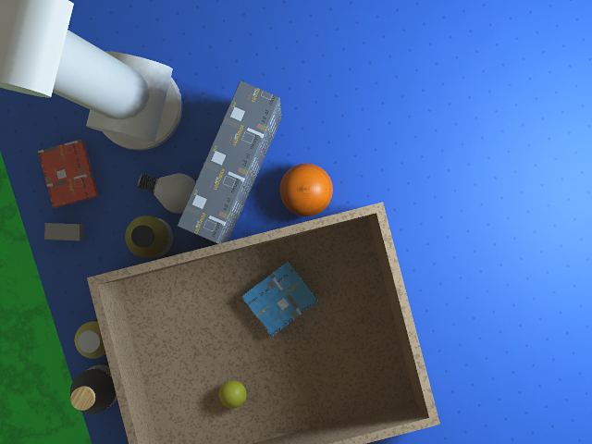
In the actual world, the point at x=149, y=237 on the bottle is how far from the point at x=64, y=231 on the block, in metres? Roughly 0.19 metres.
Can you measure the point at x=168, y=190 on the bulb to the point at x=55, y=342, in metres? 1.06 metres or so.
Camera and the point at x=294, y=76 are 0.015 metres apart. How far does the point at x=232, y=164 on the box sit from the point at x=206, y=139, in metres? I'd say 0.29 metres.
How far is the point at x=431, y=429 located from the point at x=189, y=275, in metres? Approximately 0.42 metres.
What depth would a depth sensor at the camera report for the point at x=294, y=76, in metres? I think there's been a mix-up: it looks like 2.15 metres, not 0.015 metres.
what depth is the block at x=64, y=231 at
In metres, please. It's about 2.11 metres away.
